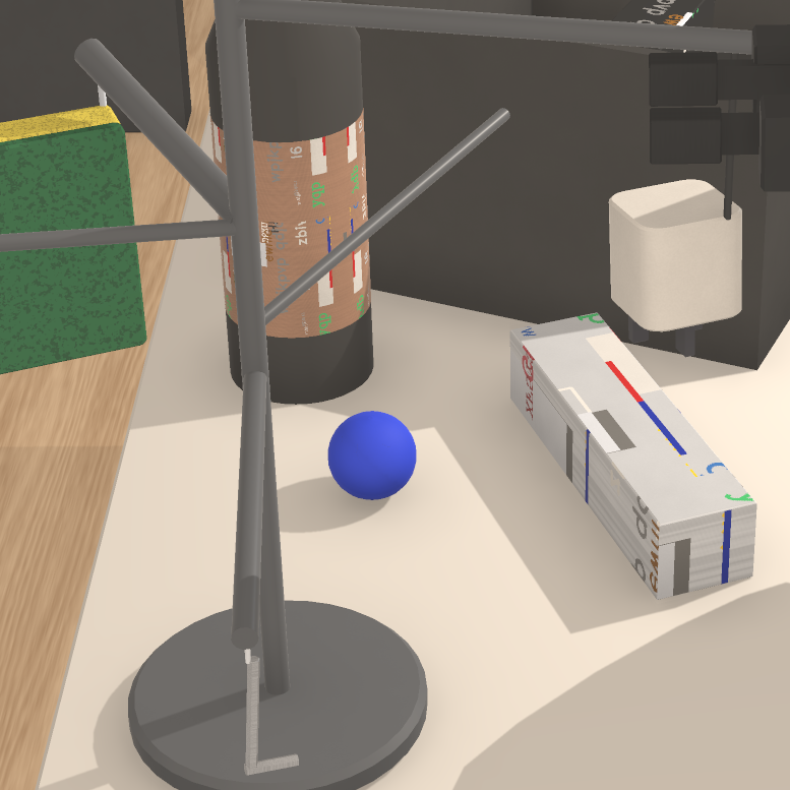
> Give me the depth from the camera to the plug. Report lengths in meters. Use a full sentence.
Seen from the camera, the plug lies at a depth of 0.817 m.
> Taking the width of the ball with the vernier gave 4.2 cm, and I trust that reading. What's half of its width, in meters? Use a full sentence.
That comes to 0.021 m.
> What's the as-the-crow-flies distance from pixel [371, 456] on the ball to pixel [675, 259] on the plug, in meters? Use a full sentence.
The Euclidean distance from pixel [371, 456] on the ball to pixel [675, 259] on the plug measures 0.318 m.
